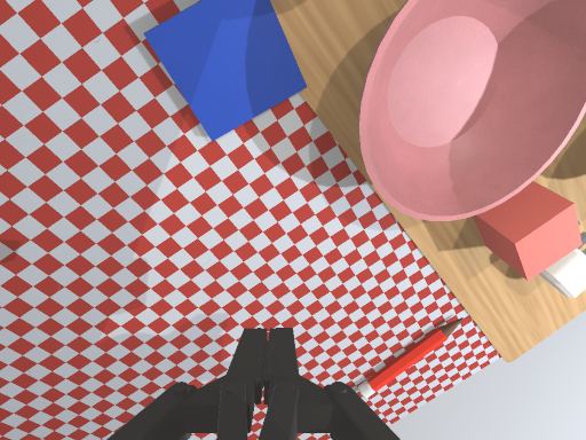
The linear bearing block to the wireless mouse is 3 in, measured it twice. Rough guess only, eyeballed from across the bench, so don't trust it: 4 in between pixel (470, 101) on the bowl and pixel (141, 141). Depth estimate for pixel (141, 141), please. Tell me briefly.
Pixel (141, 141) sits 7 in from the camera.

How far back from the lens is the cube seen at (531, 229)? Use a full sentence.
Relative to the camera, the cube seen at (531, 229) sits at a depth of 8 in.

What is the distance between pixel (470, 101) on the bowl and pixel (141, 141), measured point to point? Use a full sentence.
The distance from pixel (470, 101) on the bowl to pixel (141, 141) is 6 in.

